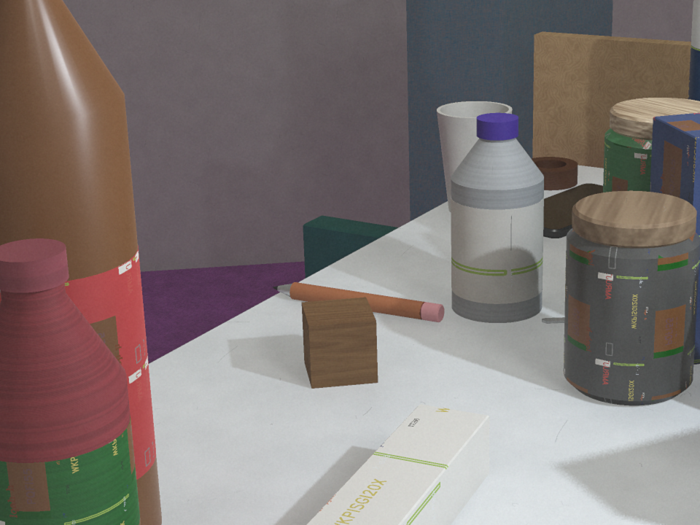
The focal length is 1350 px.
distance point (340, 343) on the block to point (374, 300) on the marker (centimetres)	13
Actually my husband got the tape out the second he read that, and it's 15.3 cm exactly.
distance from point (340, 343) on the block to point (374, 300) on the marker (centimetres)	15.3
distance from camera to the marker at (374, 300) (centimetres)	117.9
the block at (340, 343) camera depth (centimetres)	103.1
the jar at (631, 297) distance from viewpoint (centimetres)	95.9
